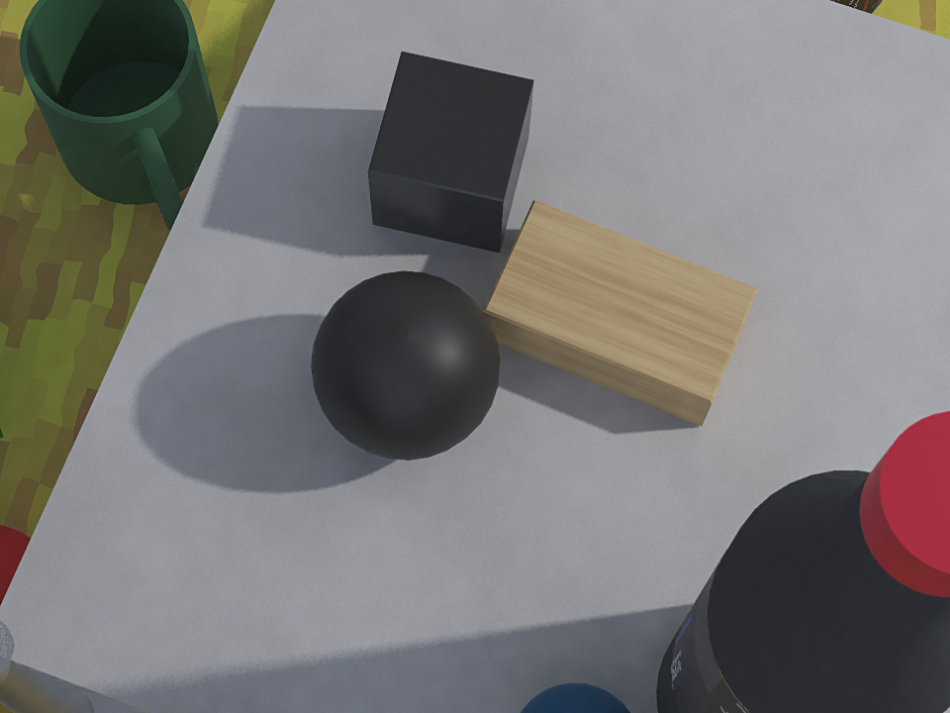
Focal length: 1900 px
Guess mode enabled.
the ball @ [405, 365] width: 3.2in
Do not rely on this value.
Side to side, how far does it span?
2.1in.

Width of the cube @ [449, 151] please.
1.7in.

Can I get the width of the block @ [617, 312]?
1.7in.

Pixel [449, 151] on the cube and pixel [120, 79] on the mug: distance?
15.4in.

